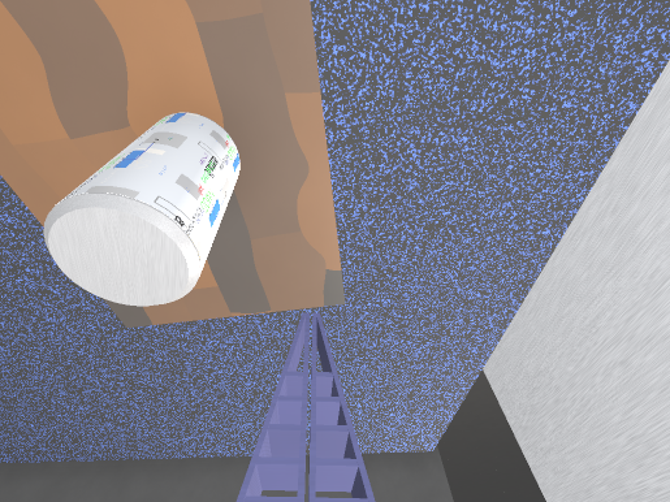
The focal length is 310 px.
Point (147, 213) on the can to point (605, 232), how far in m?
about 0.584 m
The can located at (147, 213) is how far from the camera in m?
about 0.121 m
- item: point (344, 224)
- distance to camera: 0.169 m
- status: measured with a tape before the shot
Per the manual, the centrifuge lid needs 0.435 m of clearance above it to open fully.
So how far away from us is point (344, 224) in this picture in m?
0.169 m
